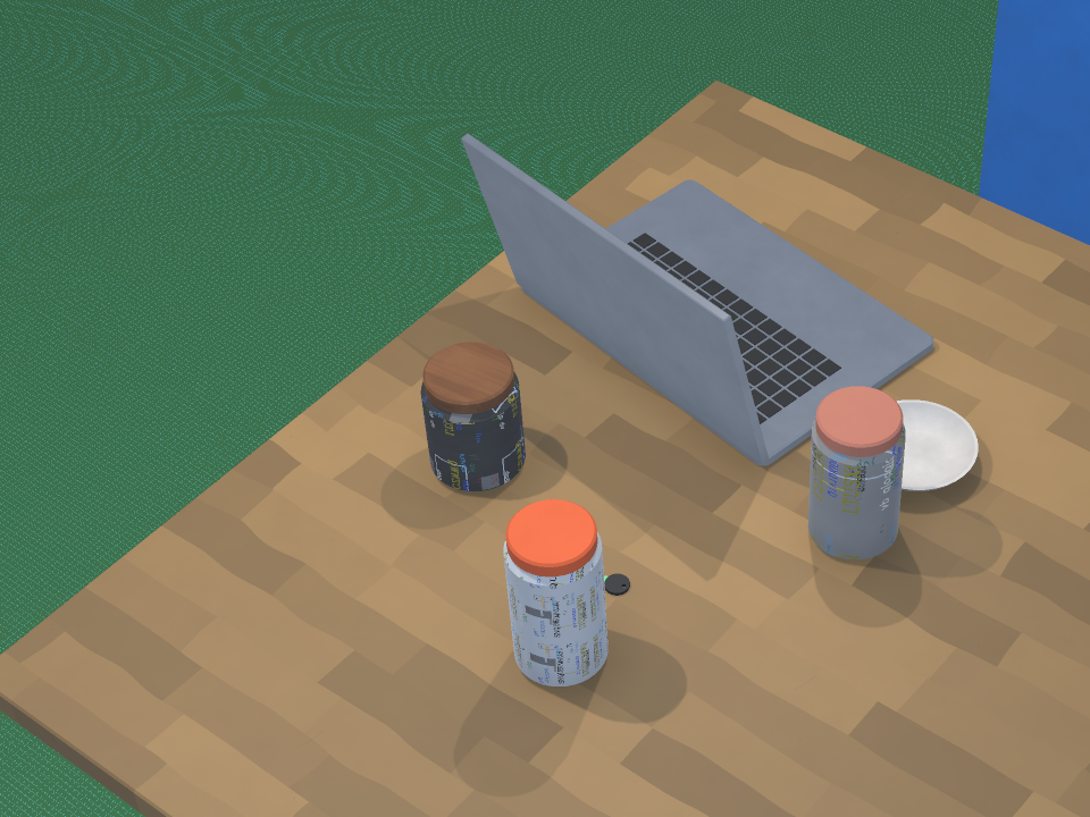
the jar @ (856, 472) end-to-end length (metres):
0.15
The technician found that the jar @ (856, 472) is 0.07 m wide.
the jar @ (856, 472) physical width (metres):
0.07
